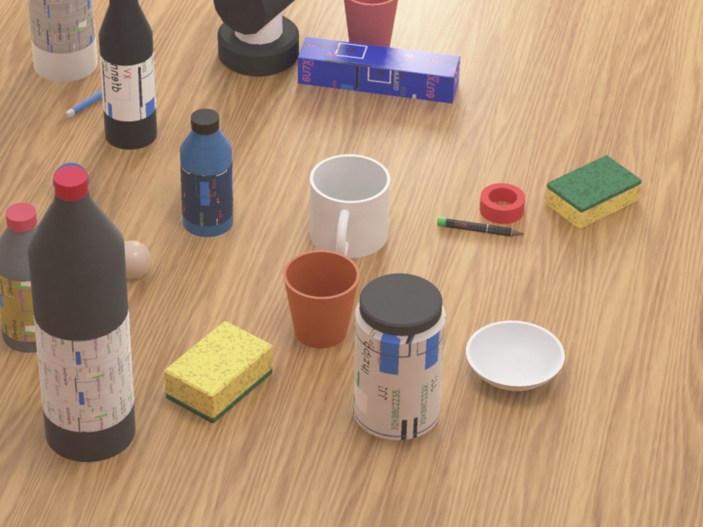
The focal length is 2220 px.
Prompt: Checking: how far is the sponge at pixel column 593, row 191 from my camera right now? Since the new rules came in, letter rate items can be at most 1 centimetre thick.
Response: About 242 centimetres from the camera.

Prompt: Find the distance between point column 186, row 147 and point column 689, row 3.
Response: Straight line: 77 centimetres.

